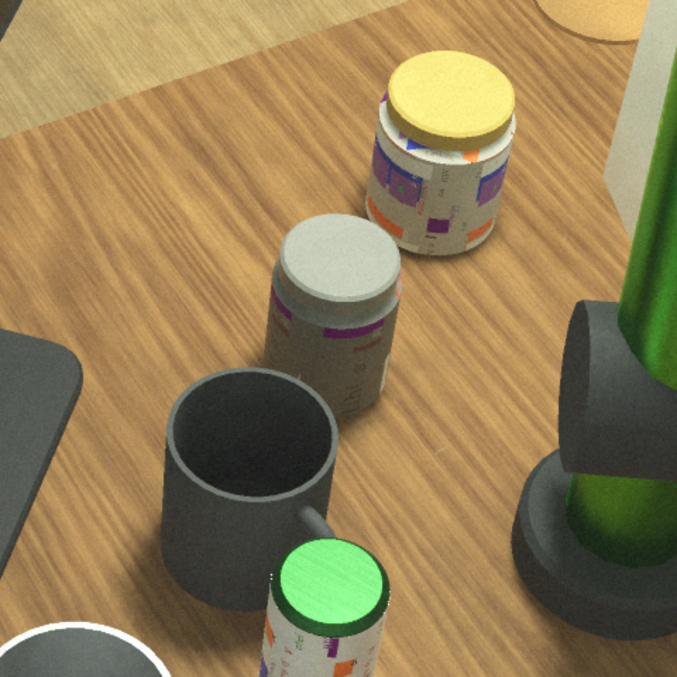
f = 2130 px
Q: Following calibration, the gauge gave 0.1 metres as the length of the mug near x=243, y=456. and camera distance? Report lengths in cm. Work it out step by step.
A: Real size ~ 10.0 cm (given)
Edge pixels: (247, 611), (251, 367)
Size in pixels = sqrt((251 - 247)**2 + (611 - 367)**2) = 244 px
Depth = focal length * real size / size in pixels = 2130 * 10.0 / 244 = 87.3 cm
